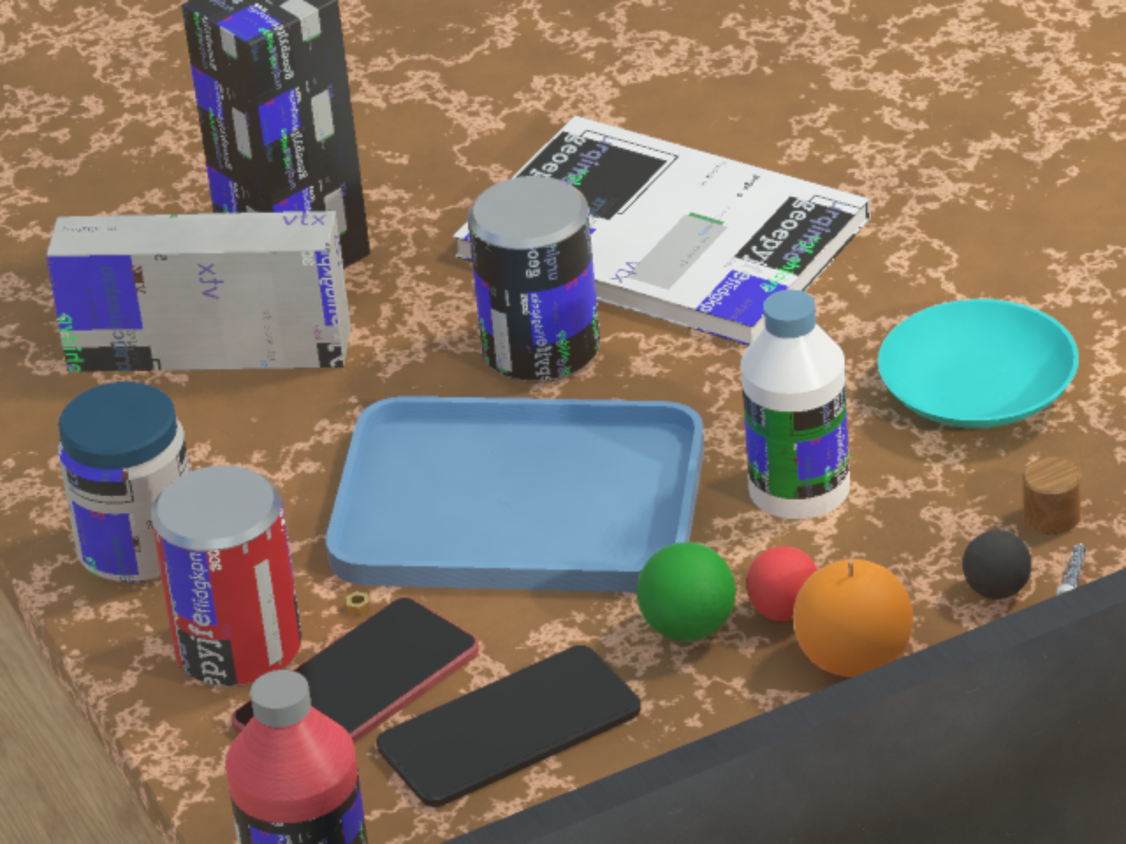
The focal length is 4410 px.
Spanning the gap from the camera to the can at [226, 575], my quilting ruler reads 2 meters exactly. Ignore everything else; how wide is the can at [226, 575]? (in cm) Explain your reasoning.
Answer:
Depth = 200.0 cm, as given
Endpoints: (164, 586), (290, 565)
Apparent size = √((290 - 164)² + (586 - 565)²) = 128 px
Physical size = depth × apparent size / focal length = 200.0 × 128 / 4410 = 5.8 cm
